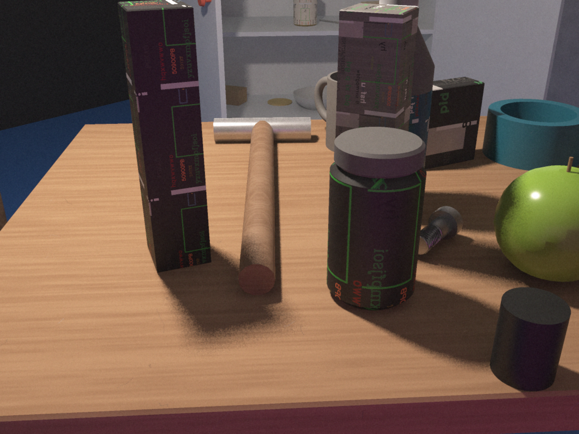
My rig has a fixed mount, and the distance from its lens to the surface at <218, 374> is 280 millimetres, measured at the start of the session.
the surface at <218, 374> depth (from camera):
280 millimetres
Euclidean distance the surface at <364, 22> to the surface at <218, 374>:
199 millimetres
